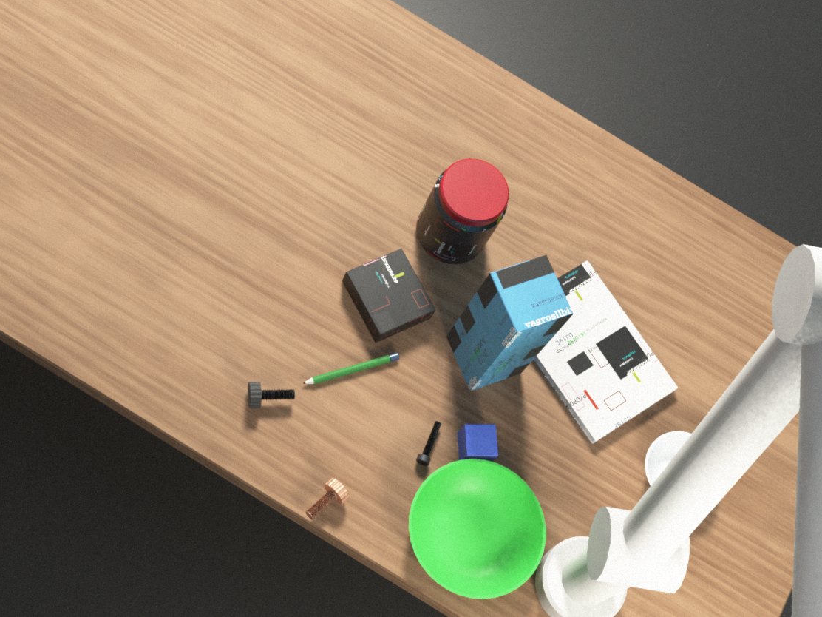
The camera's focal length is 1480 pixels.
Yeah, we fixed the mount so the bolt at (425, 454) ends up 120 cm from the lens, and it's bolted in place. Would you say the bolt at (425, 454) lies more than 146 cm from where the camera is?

no

